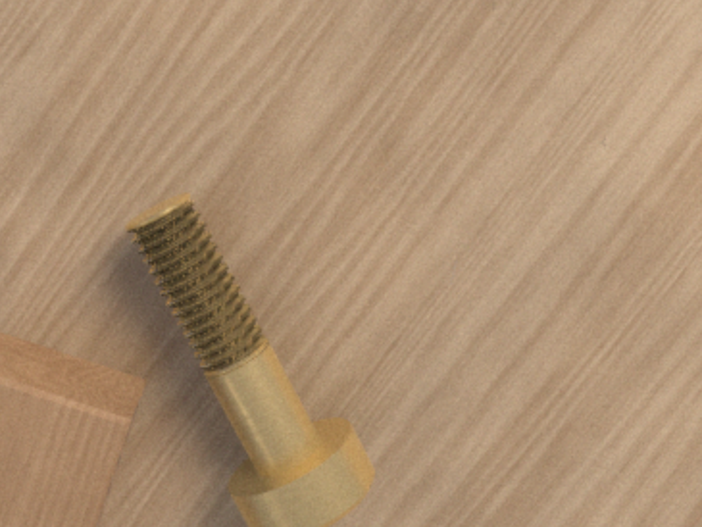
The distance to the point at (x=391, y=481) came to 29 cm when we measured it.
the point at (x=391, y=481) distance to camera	29 cm
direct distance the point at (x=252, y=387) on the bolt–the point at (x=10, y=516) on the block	6 cm
